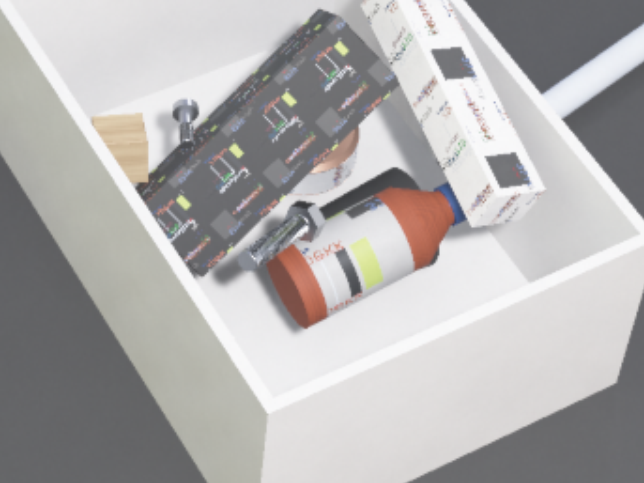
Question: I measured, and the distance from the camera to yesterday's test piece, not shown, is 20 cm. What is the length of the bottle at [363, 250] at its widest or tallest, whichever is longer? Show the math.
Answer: Depth ~ 166.7 cm
Endpoints: (278, 294), (458, 199)
Apparent size = sqrt((458 - 278)**2 + (294 - 199)**2) = 204 px
Focal length ~ 2390 px
Physical size = depth * apparent size / focal length = 166.7 * 204 / 2390 = 14.2 cm
